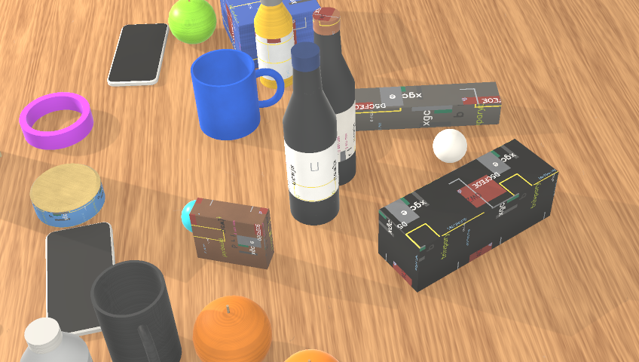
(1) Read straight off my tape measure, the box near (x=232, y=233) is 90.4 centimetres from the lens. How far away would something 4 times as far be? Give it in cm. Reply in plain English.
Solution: It works out to 361.6 centimetres.
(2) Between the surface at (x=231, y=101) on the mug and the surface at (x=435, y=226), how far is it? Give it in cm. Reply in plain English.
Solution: Straight line: 31.5 centimetres.
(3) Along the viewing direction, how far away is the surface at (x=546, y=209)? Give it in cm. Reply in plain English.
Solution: 95.8 centimetres.
